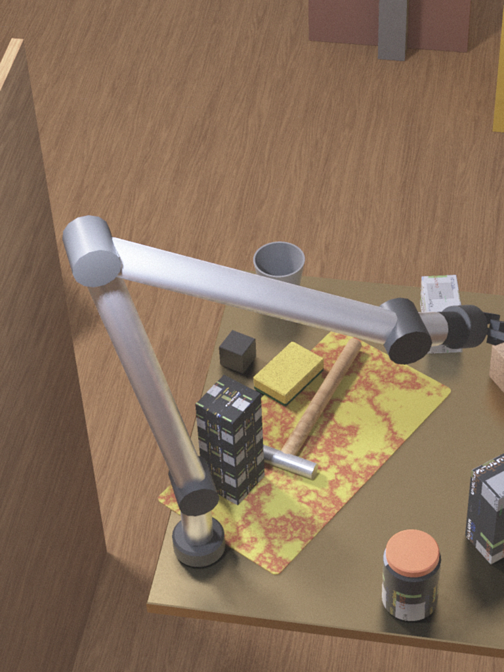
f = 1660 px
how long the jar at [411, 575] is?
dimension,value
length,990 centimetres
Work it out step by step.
990 centimetres can't be right, so I'll go by the picture.
Depth ≈ 244.6 cm
Edges: (409, 620), (413, 530)
Size in pixels = sqrt((413 - 409)^2 + (620 - 530)^2) = 90 px
Real size = depth * size in pixels / focal length = 244.6 * 90 / 1660 = 13.3 cm
